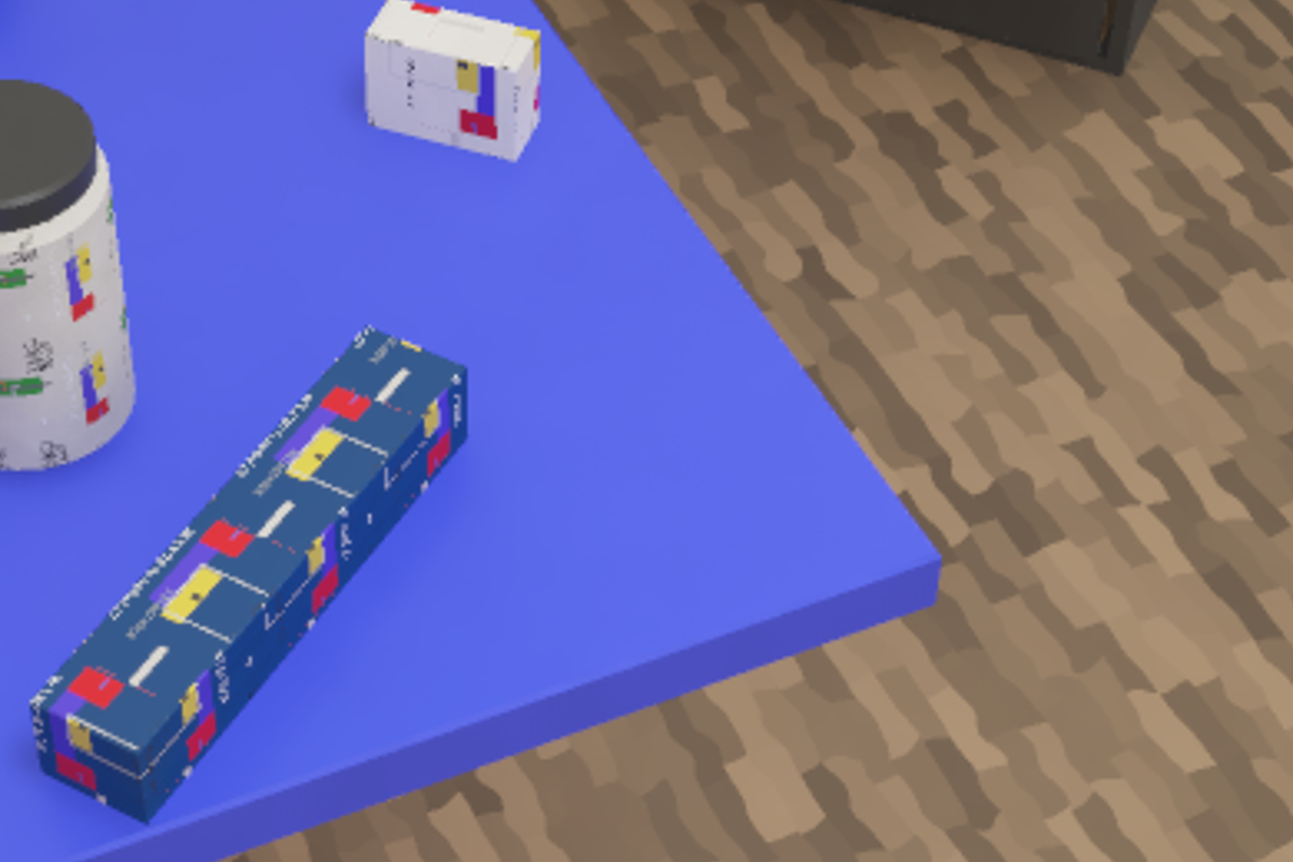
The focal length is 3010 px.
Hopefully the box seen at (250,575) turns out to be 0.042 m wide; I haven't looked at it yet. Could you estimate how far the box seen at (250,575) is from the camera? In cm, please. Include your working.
Actual size ≈ 5.5 cm
Endpoints: (194, 520), (314, 620)
Apparent size = √((314 − 194)² + (620 − 520)²) = 156 px
Distance from the camera = focal length × actual size ÷ apparent size = 3010 × 5.5 ÷ 156 = 106.1 cm
